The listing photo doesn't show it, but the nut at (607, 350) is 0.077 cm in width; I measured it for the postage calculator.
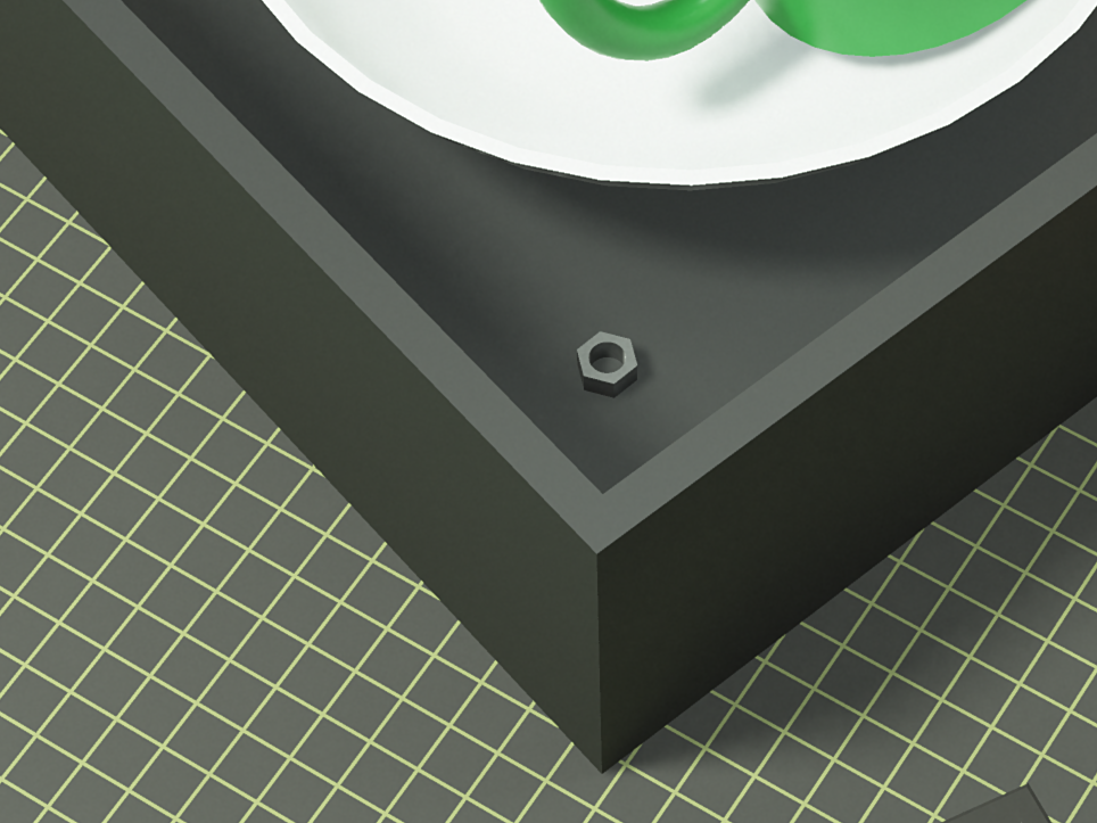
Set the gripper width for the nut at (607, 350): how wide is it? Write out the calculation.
0.077 cm can't be right, so I'll go by the picture.
Depth ≈ 64.9 cm
Endpoints: (579, 372), (634, 357)
Apparent size = √((634 - 579)² + (372 - 357)²) = 57 px
Focal length ≈ 3710 px
Physical size = depth · apparent size / focal length = 64.9 · 57 / 3710 = 1.0 cm
